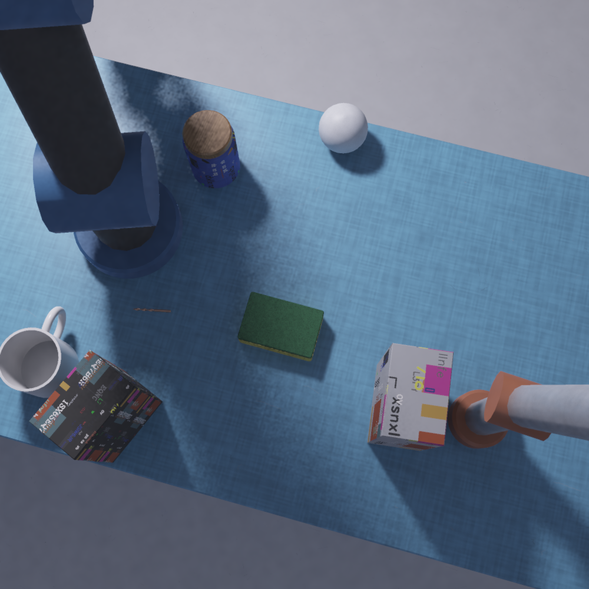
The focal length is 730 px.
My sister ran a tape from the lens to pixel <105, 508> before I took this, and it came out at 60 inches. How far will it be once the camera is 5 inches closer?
55 inches
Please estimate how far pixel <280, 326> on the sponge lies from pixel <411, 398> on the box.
8.6 inches
